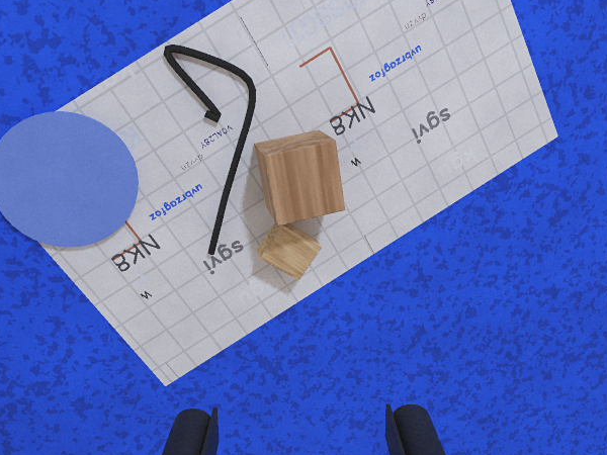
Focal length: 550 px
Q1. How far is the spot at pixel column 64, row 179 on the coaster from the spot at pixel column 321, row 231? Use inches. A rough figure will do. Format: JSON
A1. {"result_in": 7}

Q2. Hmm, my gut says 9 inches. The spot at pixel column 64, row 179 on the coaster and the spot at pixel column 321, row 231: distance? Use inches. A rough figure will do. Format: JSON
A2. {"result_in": 7}

